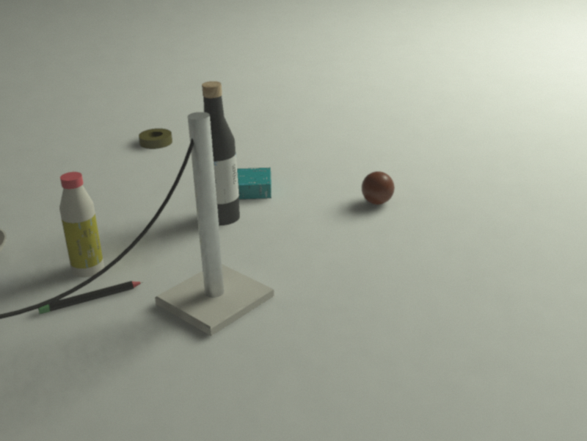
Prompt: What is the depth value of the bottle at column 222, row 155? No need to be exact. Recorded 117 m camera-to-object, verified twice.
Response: It looks closer to 117 cm, so I'd double-check that 117 m.

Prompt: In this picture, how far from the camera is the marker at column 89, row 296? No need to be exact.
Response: 104 cm

